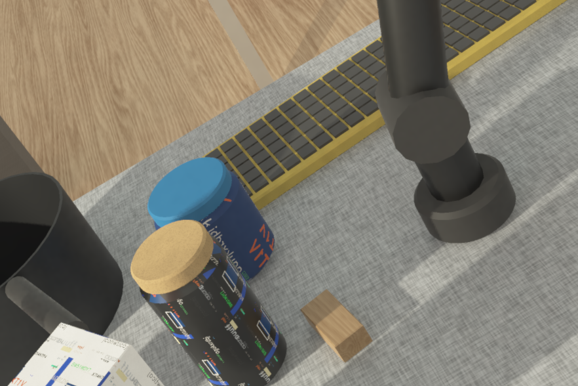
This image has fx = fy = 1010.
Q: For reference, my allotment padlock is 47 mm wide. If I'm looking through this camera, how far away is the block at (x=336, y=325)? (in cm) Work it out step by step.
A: Physical size: about 2.9 cm
Endpoints: (322, 337), (350, 312)
Size in pixels = sqrt((350 - 322)^2 + (337 - 312)^2) = 38 px
Depth = focal length * physical size / size in pixels = 1010 * 2.9 / 38 = 77.1 cm
